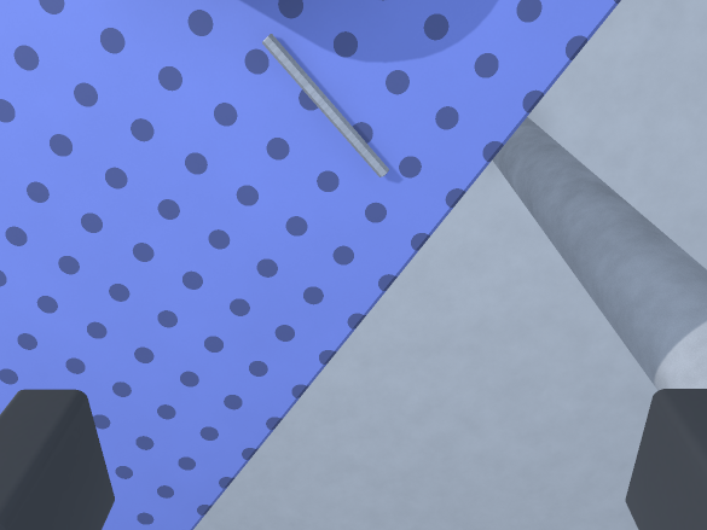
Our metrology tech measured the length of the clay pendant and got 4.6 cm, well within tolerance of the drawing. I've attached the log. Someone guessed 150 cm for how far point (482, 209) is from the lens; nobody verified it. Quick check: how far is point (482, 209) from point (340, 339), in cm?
88
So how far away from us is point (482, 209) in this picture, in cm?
111.8
